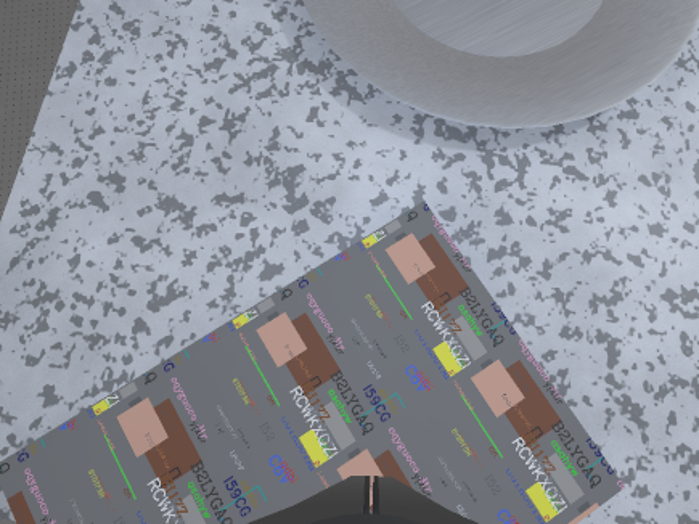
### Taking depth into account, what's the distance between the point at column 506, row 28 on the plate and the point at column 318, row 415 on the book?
about 24.9 cm

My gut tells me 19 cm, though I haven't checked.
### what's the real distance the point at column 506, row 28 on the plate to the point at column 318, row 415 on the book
about 24.9 cm

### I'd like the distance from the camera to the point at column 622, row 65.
about 27.5 cm

